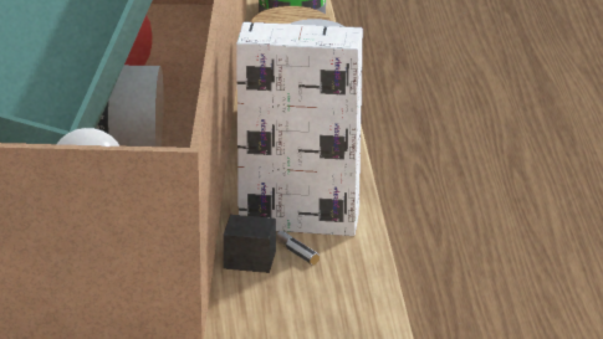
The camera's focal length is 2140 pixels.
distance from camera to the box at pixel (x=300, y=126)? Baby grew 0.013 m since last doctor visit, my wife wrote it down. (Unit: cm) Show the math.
Real size ≈ 9.6 cm
Endpoints: (237, 128), (359, 130)
Size in pixels = sqrt((359 - 237)^2 + (130 - 128)^2) = 122 px
Depth = focal length * real size / size in pixels = 2140 * 9.6 / 122 = 168.4 cm
